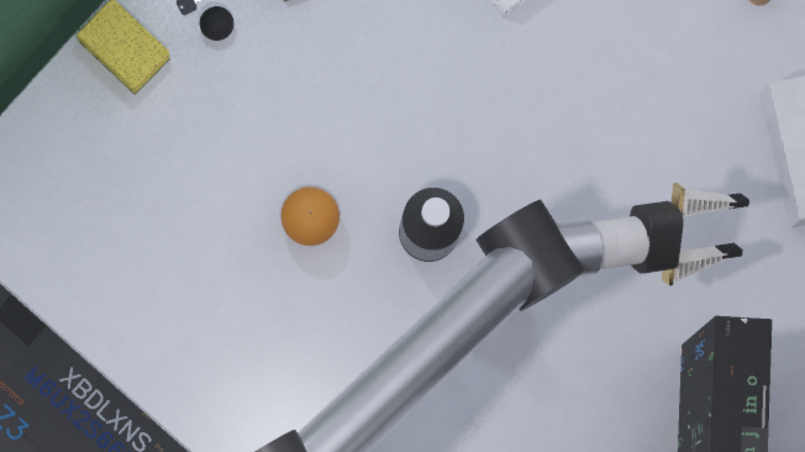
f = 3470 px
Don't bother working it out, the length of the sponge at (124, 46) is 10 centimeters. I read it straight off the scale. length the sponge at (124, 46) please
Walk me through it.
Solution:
True span ≈ 10.0 cm, as given
There's nothing to calculate: the length is 10.0 cm.
